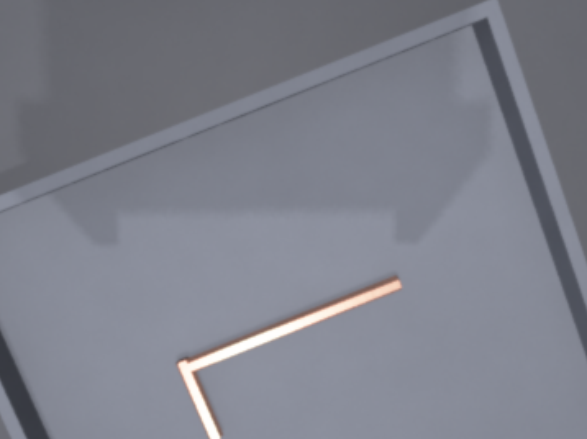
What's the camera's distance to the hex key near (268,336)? 18.9 cm.
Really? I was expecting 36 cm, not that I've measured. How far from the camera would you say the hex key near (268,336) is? 18.9 cm.
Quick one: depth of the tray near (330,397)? 19.6 cm.
